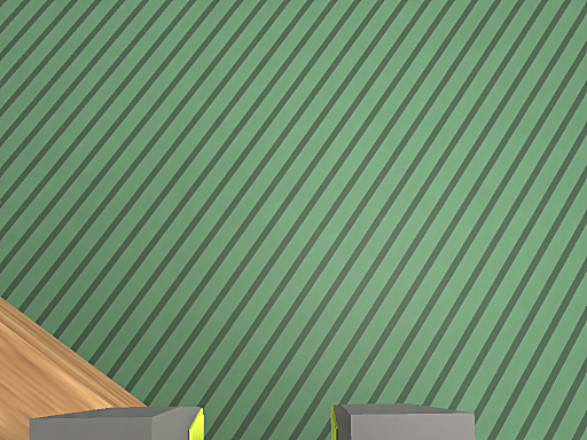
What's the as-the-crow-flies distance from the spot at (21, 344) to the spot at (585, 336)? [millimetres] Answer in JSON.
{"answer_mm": 980}
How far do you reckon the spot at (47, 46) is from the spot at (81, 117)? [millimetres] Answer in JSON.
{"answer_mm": 192}
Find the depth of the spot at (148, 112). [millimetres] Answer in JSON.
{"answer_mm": 950}
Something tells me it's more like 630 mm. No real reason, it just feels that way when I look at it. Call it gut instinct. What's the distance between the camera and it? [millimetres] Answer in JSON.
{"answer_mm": 950}
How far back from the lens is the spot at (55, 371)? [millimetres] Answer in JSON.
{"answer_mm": 203}
